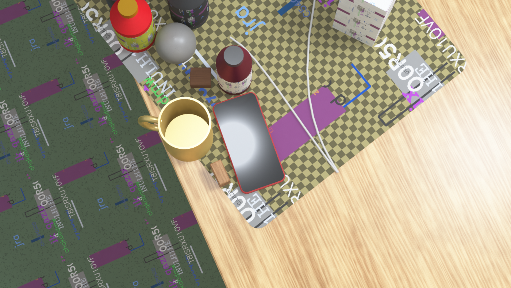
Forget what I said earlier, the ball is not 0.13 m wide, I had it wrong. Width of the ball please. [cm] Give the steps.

Depth ≈ 174.2 cm
Edges: (154, 43), (196, 43)
Size in pixels = 196 - 154 = 42 px
Focal length ≈ 1100 px
Physical size = depth × size in pixels / focal length = 174.2 × 42 / 1100 = 6.7 cm
